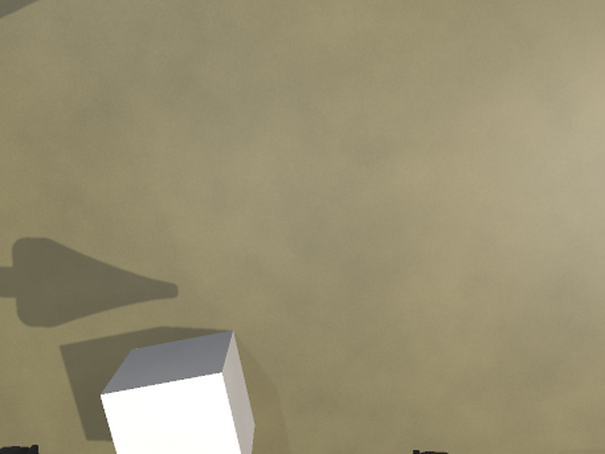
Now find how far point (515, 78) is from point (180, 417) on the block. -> about 173 millimeters
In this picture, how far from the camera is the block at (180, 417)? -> about 205 millimeters
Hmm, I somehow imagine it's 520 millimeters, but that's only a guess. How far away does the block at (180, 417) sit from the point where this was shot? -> about 205 millimeters
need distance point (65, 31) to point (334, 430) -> about 190 millimeters
